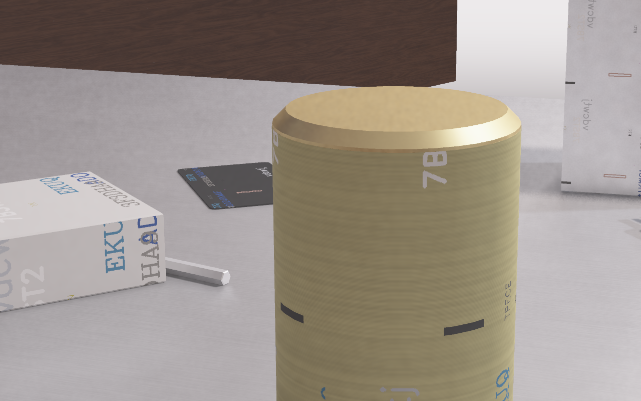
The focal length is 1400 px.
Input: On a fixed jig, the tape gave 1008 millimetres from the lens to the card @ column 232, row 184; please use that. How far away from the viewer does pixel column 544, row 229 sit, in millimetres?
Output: 899 millimetres
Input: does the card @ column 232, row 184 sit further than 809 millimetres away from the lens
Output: yes
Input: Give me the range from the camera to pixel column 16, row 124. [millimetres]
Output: 1216 millimetres
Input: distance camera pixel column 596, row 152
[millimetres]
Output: 972 millimetres
